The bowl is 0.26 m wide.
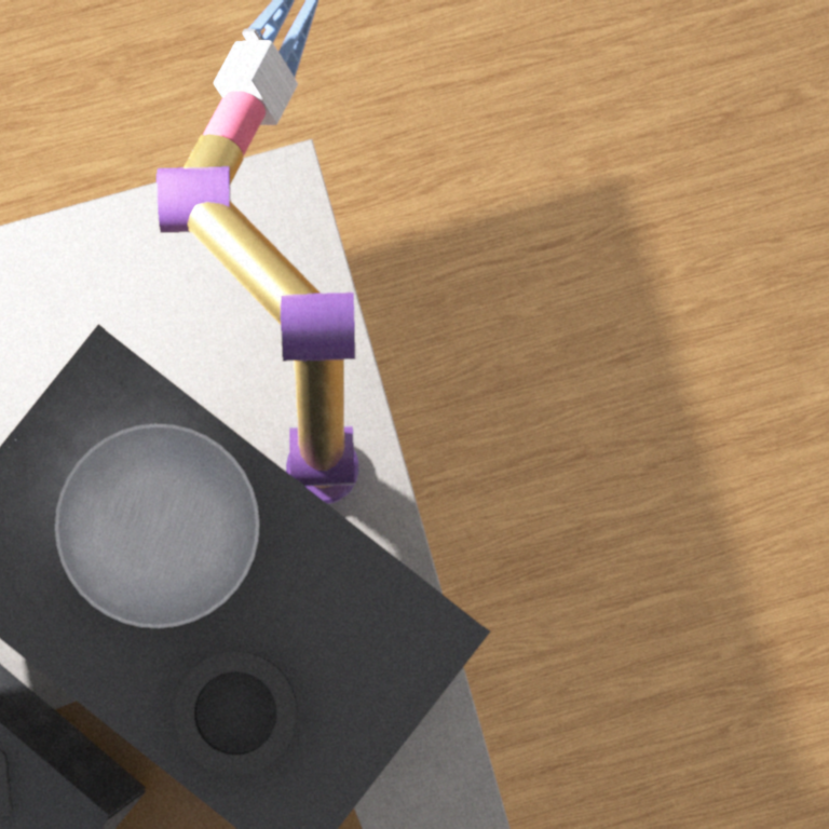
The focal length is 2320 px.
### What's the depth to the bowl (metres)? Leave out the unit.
3.02

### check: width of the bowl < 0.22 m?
no

